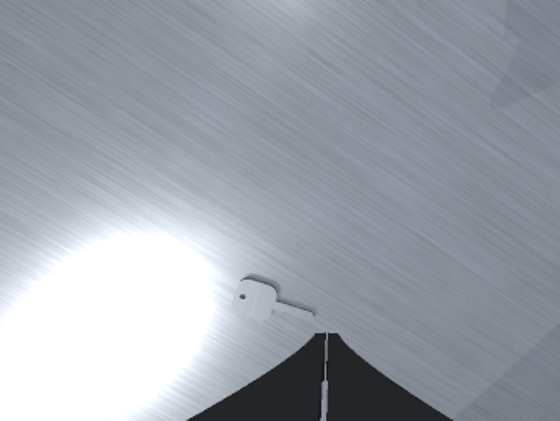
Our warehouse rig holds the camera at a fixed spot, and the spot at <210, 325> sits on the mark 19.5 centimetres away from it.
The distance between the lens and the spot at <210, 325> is 19.5 centimetres.
